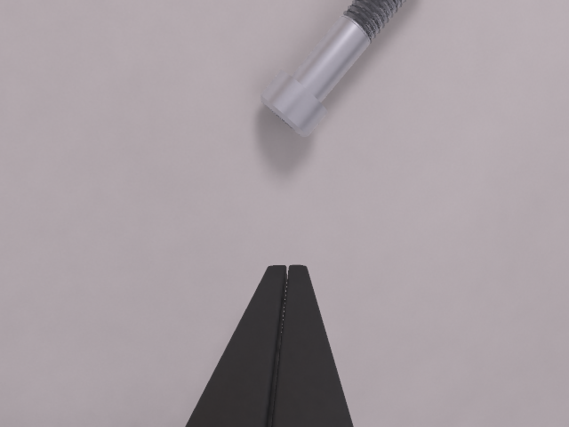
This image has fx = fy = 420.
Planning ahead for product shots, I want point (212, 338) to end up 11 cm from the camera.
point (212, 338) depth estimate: 16 cm.
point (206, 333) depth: 16 cm.
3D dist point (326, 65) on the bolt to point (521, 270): 15 cm.
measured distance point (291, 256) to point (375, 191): 4 cm.
